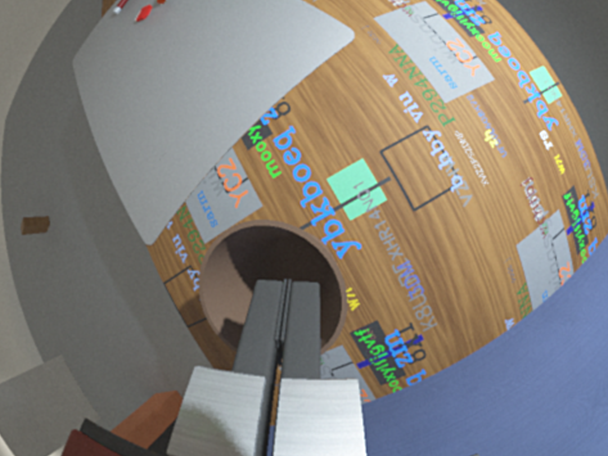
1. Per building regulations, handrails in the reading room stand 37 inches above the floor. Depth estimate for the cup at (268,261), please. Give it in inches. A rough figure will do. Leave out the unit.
9
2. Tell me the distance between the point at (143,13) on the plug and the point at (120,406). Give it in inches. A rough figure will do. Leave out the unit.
95
